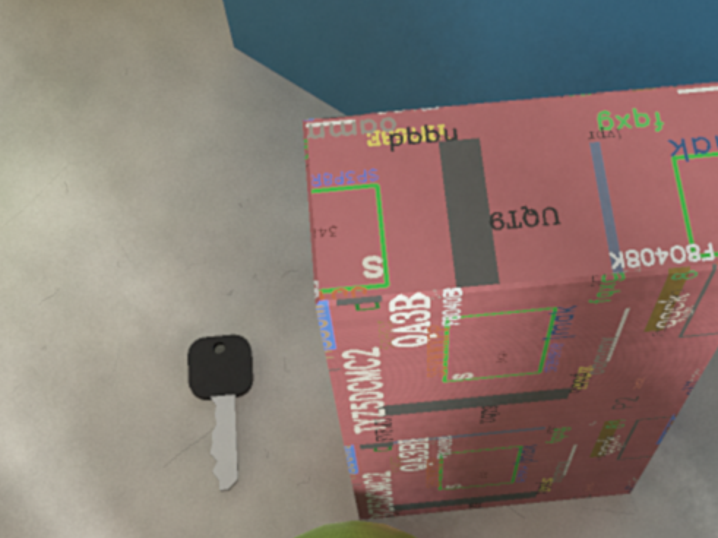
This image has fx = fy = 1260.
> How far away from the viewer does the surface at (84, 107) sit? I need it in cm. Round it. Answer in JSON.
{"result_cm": 46}
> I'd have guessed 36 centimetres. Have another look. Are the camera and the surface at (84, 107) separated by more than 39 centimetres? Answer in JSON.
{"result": true}
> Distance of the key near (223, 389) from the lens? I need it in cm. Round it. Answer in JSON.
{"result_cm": 41}
